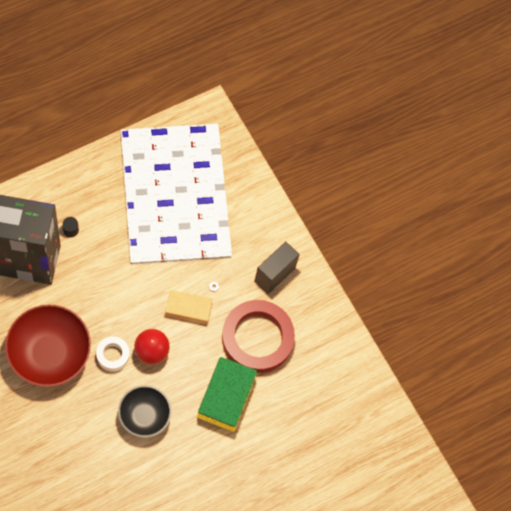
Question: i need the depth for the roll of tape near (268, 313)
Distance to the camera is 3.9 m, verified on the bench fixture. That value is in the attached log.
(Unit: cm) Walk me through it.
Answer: Depth = 390.0 cm (from the question)
Answer: 390.0 cm
